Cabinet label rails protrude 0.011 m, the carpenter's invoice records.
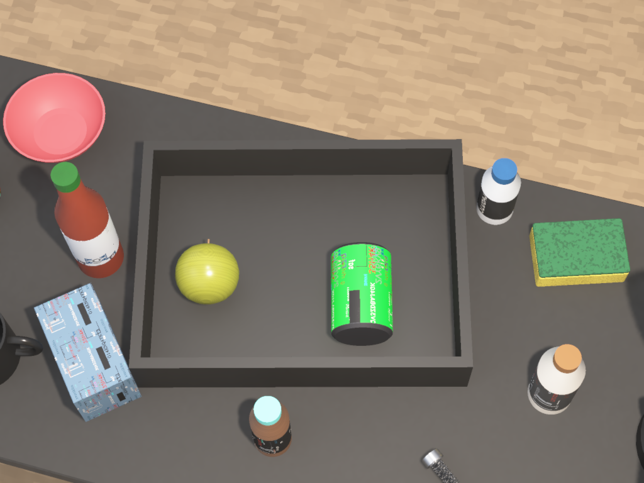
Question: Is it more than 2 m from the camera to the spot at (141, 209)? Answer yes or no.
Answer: no

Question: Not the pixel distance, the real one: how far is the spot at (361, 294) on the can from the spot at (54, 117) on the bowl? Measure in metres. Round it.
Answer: 0.5 m

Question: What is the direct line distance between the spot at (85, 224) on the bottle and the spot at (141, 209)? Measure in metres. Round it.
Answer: 0.1 m

